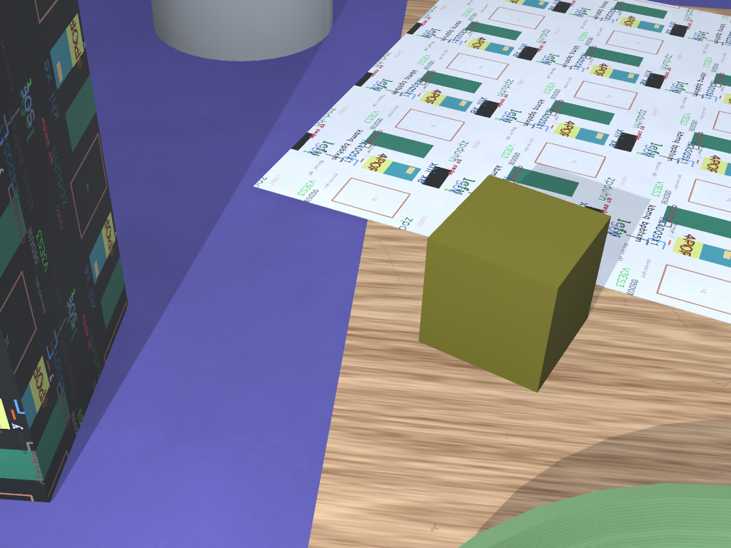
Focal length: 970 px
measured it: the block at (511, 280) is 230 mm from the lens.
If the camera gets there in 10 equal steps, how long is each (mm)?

23 millimeters.

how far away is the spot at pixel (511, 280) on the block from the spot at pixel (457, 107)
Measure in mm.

144 millimeters.

